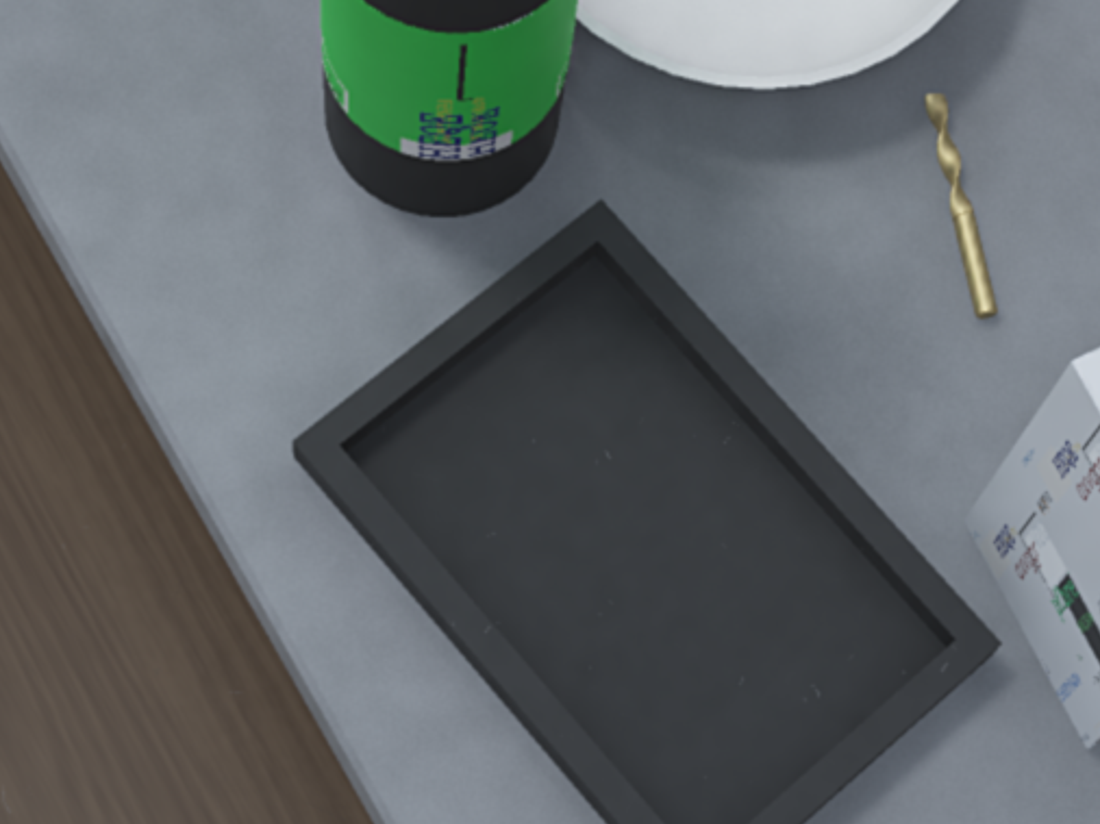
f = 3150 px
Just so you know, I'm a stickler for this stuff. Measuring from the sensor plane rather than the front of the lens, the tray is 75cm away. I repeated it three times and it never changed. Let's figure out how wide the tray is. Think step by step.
Distance from the camera = 75.0 cm (your figure)
Opposite edges: (490, 684), (794, 413)
Span in pixels = √((794 − 490)² + (684 − 413)²) = 407 px
Actual span = distance from the camera × span in pixels / focal length = 75.0 × 407 / 3150 = 9.7 cm
